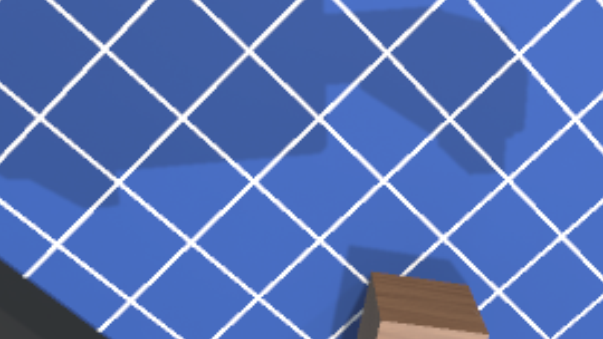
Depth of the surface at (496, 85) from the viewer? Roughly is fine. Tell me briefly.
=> The surface at (496, 85) sits about 21 cm away.
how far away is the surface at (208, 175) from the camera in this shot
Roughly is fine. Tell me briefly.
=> Its depth is about 22 cm.
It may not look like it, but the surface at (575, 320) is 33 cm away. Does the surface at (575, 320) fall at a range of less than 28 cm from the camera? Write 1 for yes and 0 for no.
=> 0
